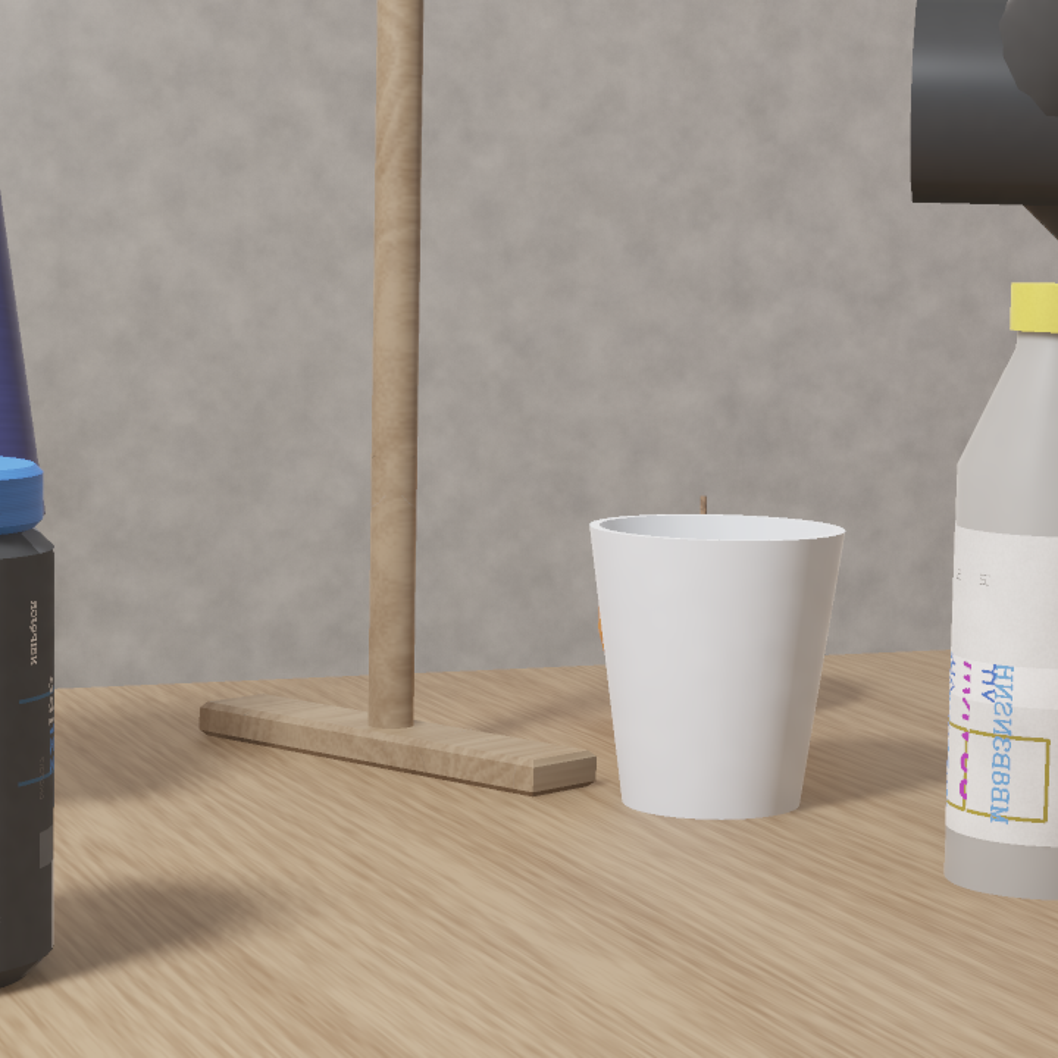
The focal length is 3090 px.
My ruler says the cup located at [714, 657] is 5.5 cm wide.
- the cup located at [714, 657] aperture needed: 5.5 cm
